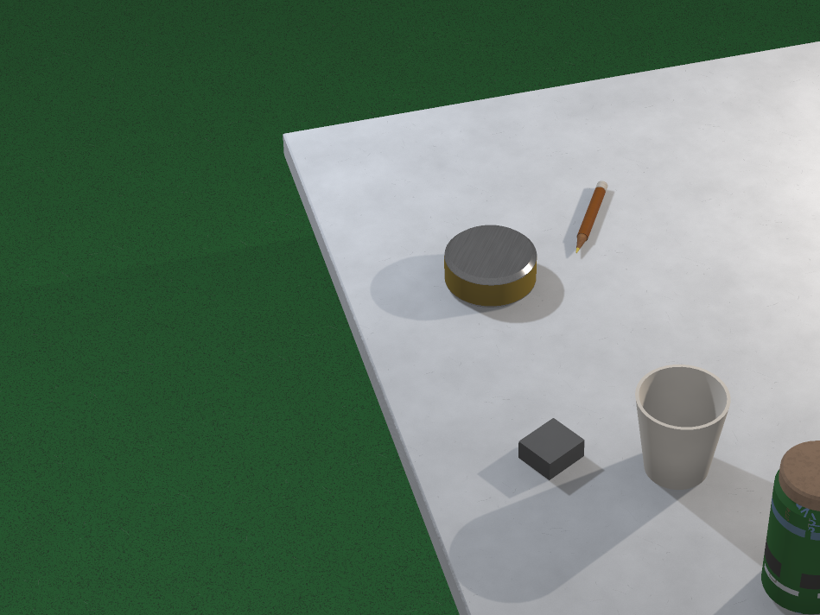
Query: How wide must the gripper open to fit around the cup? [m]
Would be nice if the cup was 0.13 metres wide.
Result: 0.07 metres wide.
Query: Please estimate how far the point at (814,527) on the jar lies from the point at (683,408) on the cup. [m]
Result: approx 0.22 metres
